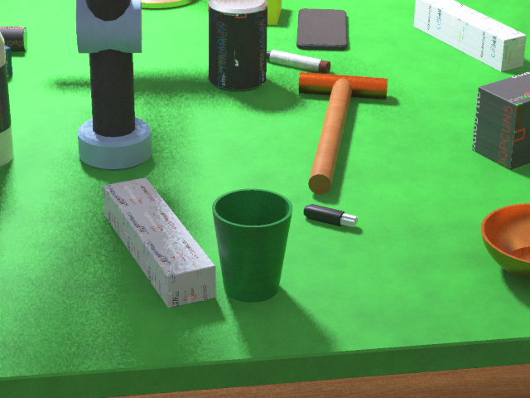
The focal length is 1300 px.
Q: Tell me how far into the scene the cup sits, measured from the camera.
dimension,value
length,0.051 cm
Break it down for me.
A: 0.051 cm can't be right, so I'll go by the picture.
True size ≈ 10.5 cm
Opposite edges: (237, 299), (255, 189)
Size in pixels = √((255 - 237)² + (299 - 189)²) = 111 px
Depth = focal length · true size / size in pixels = 1300 · 10.5 / 111 = 123.0 cm
